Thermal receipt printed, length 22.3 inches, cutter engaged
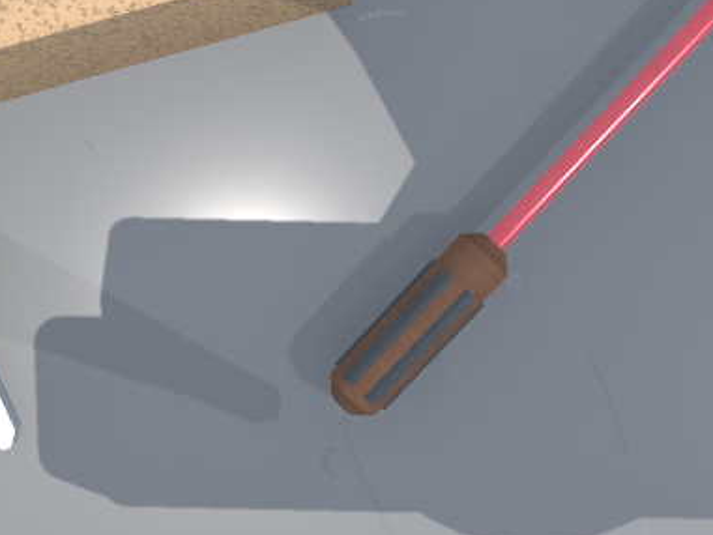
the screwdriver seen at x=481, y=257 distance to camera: 6.4 inches.
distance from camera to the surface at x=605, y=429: 7.1 inches.
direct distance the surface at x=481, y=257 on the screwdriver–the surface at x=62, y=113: 3.4 inches.
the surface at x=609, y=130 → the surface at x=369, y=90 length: 1.8 inches.
